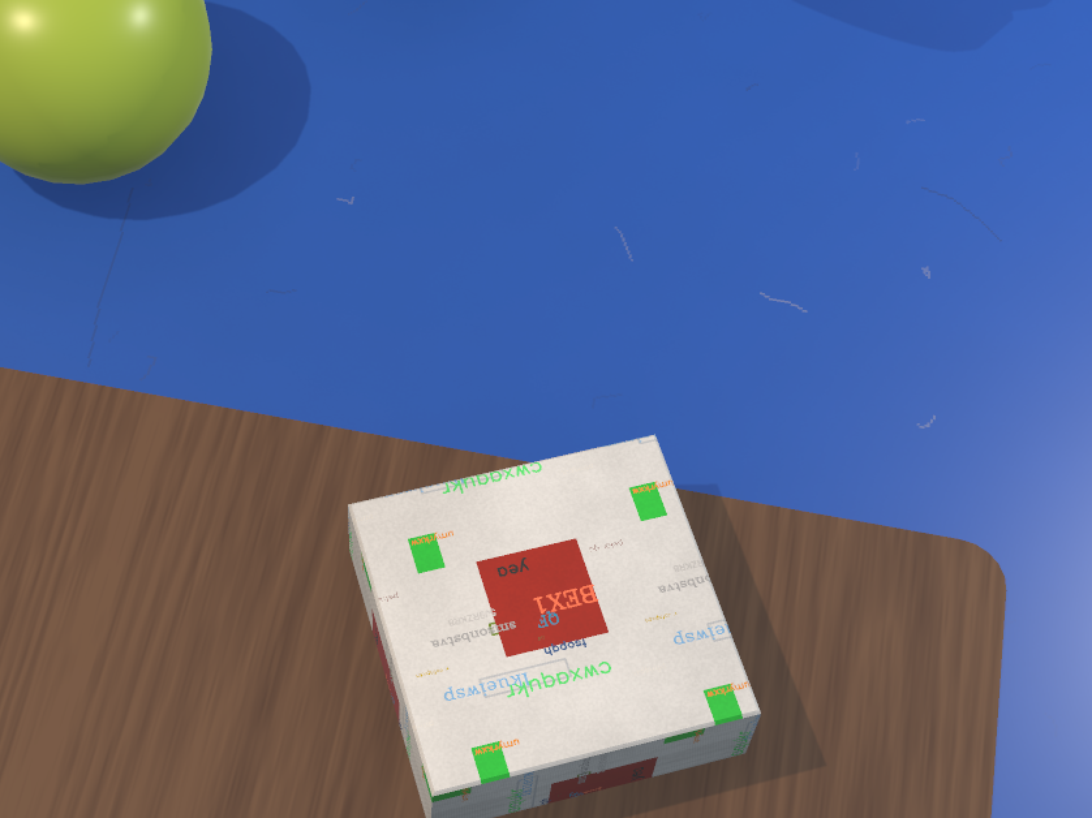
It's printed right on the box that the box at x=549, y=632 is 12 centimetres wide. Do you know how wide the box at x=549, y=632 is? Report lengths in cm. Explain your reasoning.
Physical size = 12.0 cm (from the question)
So the width is 12.0 cm.
